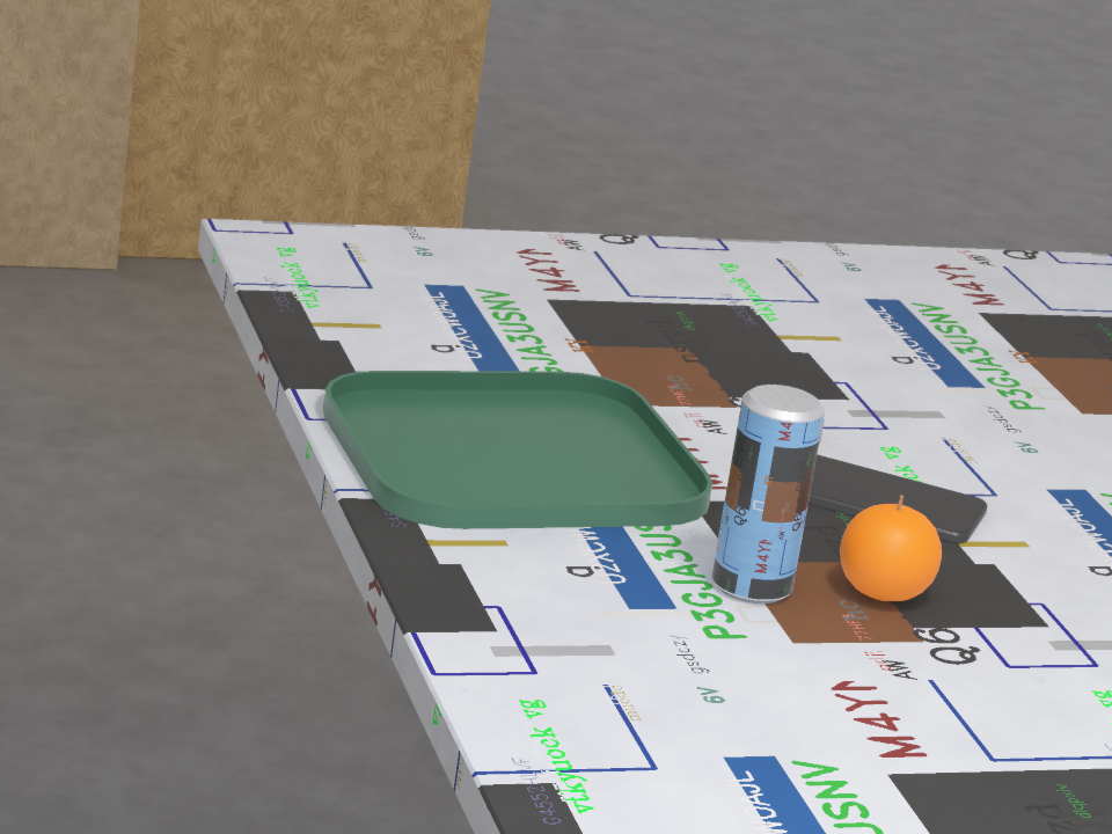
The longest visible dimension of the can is 0.14 metres.
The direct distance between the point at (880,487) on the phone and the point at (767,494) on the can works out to 0.24 metres.
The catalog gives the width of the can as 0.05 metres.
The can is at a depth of 1.91 metres.
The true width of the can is 0.05 metres.
